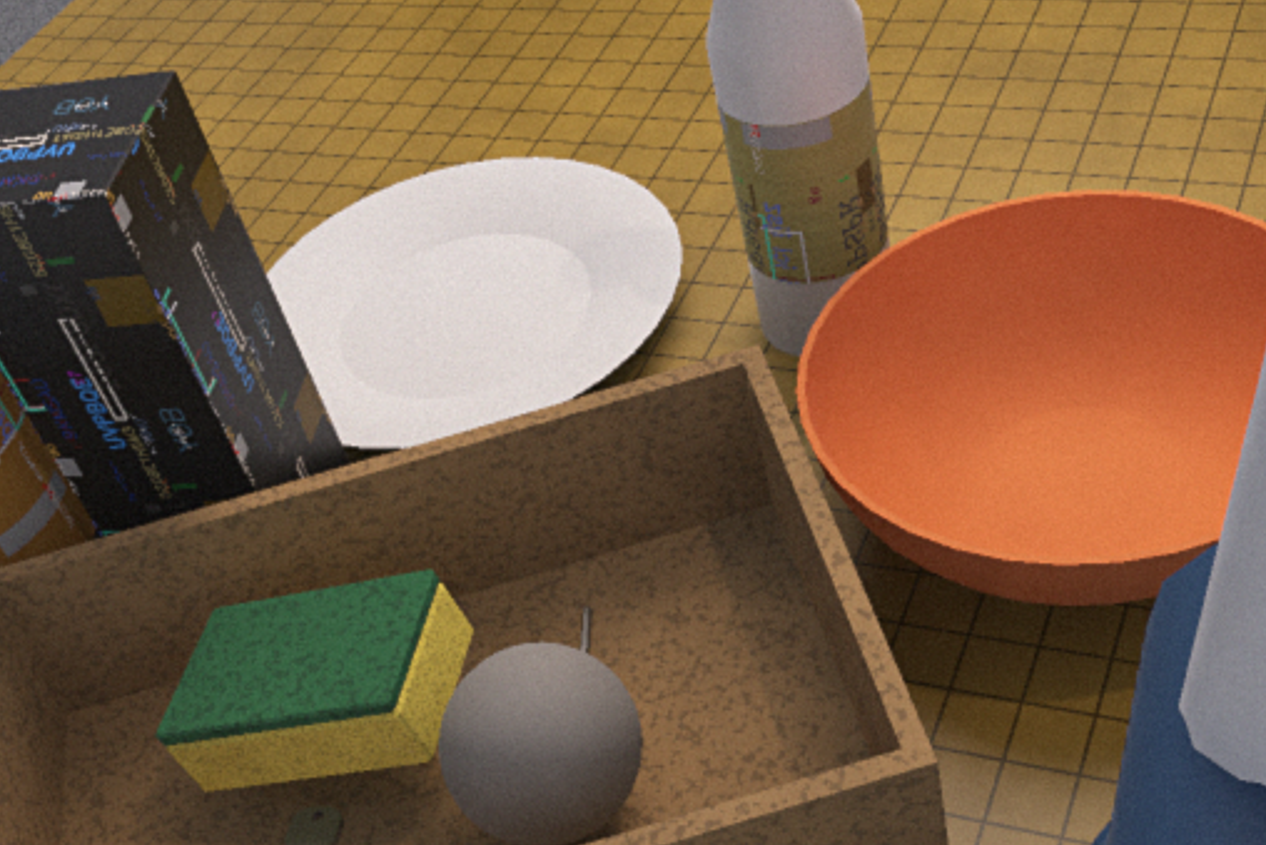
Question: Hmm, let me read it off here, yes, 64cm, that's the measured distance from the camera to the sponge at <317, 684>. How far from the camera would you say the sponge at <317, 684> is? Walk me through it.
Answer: Depth = 64.0 cm (from the question)
Answer: 64.0 cm
